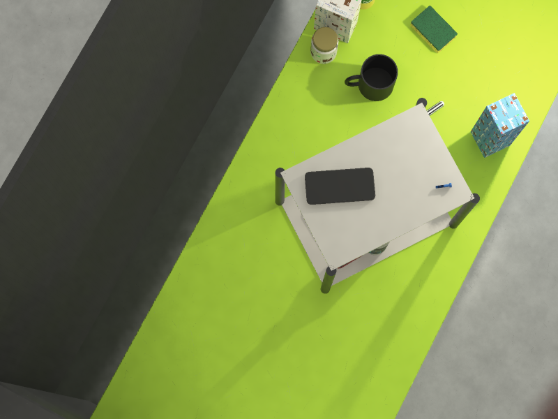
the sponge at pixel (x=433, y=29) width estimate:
0.07 m.
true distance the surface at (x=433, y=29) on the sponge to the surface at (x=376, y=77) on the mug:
0.18 m.
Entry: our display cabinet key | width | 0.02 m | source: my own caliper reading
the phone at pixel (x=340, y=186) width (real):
0.07 m.
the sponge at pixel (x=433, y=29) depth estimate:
2.8 m.
